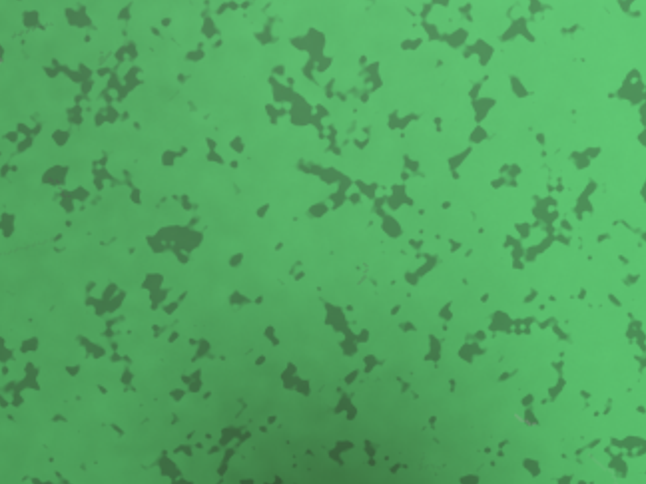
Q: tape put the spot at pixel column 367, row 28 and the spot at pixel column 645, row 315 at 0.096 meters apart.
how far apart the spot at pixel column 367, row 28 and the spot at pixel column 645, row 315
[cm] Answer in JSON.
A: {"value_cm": 9.6}
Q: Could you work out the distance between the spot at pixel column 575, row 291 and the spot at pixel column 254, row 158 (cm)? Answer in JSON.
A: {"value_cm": 8.3}
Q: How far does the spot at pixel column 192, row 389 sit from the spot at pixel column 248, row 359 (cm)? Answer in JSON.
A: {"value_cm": 1.5}
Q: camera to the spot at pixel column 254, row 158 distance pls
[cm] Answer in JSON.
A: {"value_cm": 23}
